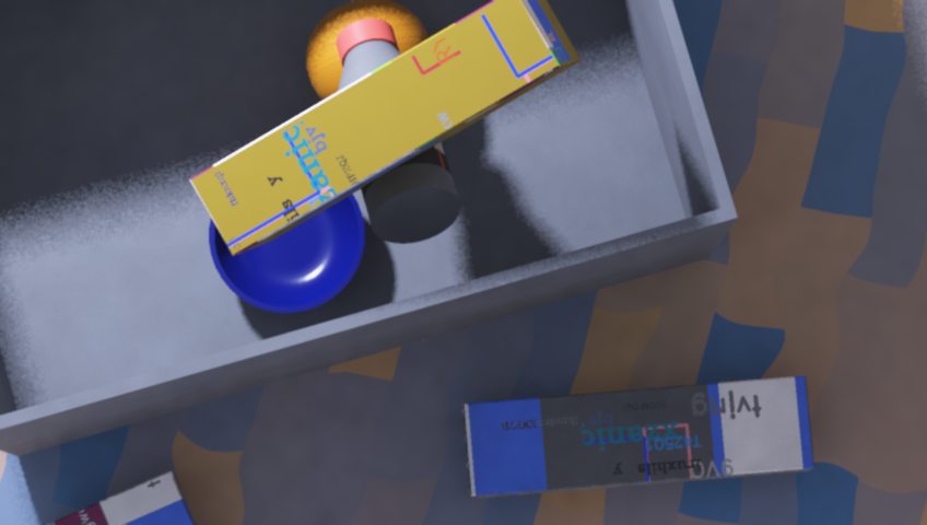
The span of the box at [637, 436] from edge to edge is 0.05 m.
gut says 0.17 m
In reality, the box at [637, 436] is 0.05 m wide.
